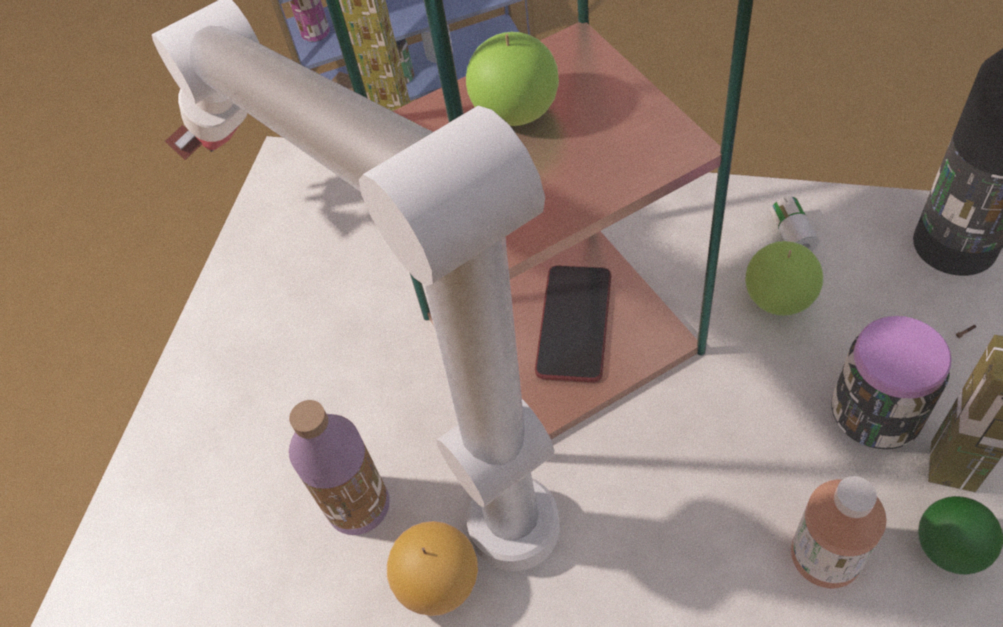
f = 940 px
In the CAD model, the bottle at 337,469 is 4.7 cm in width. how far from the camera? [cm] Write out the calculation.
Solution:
Actual size ≈ 4.7 cm (from the question)
Endpoints: (303, 483), (367, 449)
Size in pixels = √((367 - 303)² + (483 - 449)²) = 72 px
Distance = focal length · actual size / size in pixels = 940 · 4.7 / 72 = 61.4 cm
